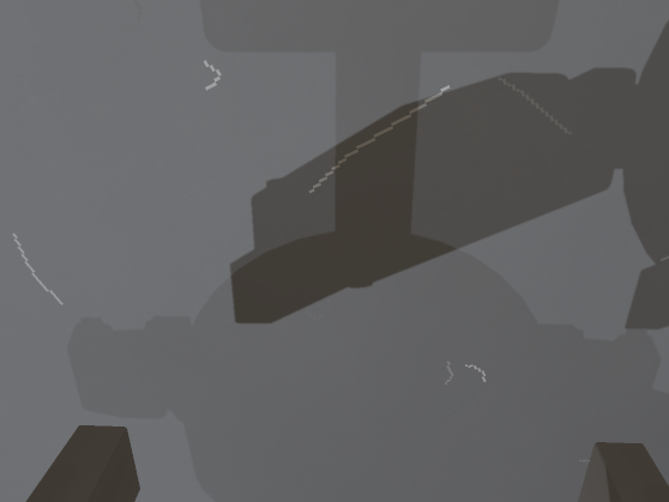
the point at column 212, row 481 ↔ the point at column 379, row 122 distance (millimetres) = 103
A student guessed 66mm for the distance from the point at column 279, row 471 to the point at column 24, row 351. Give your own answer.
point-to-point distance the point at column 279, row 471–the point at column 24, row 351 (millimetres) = 67
